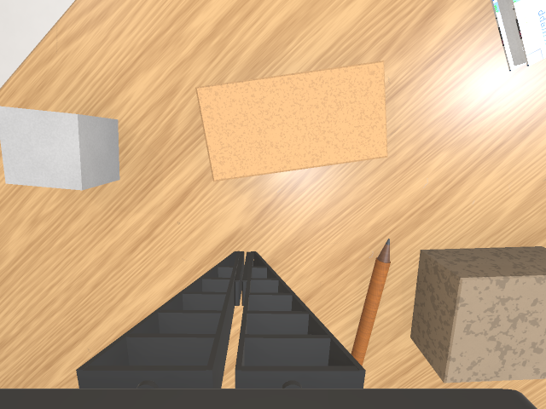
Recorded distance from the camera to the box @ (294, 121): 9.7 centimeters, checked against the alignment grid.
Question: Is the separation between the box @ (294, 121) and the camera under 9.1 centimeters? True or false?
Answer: false

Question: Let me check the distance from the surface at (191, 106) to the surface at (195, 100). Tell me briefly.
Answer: The surface at (191, 106) and the surface at (195, 100) are 0.3 centimeters apart.

